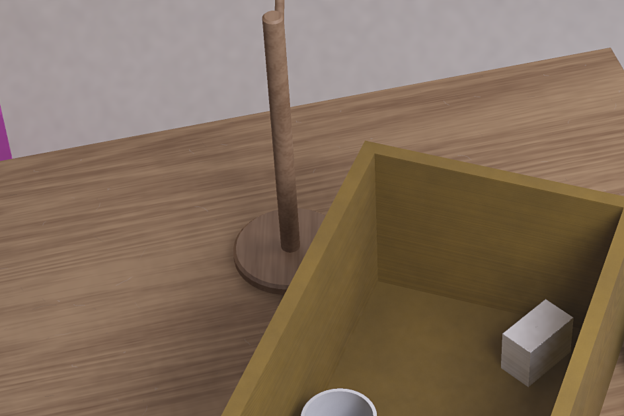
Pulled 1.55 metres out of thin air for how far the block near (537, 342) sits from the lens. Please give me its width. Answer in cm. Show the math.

Depth ≈ 160.3 cm
Edge pixels: (519, 320), (555, 364)
Apparent size = √((555 − 519)² + (364 − 320)²) = 57 px
Focal length ≈ 1740 px
True size = depth × apparent size ÷ focal length = 160.3 × 57 ÷ 1740 = 5.3 cm
